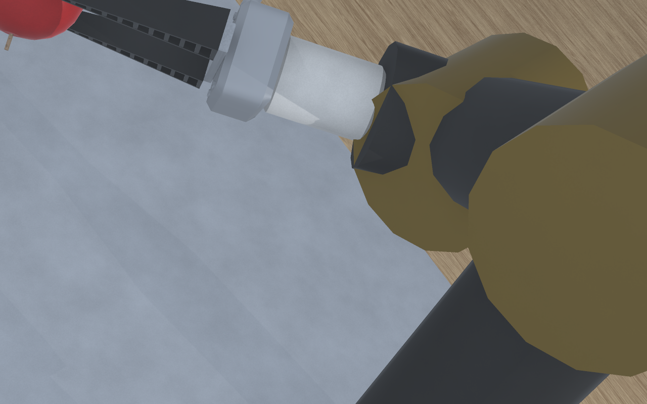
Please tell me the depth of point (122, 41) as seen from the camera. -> Its depth is about 770 mm.
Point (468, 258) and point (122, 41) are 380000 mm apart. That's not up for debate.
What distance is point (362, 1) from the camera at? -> The camera is 2803 mm from point (362, 1).
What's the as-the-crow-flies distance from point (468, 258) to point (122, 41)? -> I think there's been a mix-up: it looks like 1748 mm, not 380000 mm.
